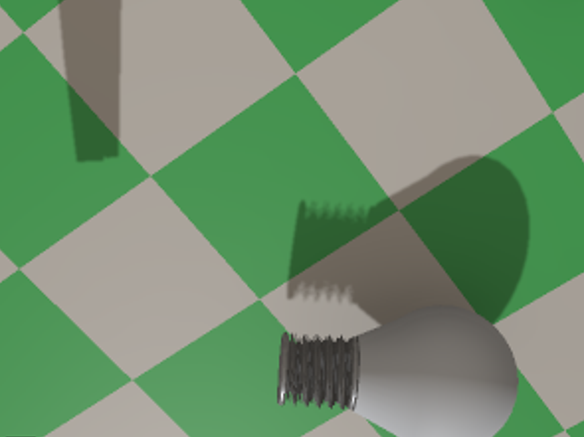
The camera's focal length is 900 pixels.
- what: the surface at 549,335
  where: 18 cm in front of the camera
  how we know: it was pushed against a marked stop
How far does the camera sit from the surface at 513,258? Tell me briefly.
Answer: 17.2 cm from the camera.
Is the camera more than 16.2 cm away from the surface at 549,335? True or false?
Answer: true
